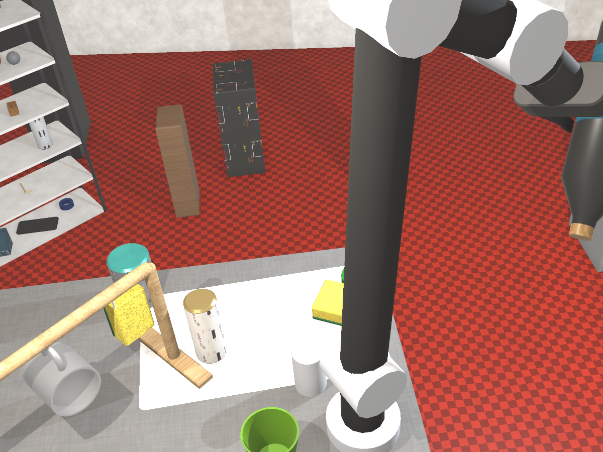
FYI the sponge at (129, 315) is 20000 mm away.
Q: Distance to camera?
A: 20000 mm can't be right. It looks like about 1067 mm.
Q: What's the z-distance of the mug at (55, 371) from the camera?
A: 979 mm
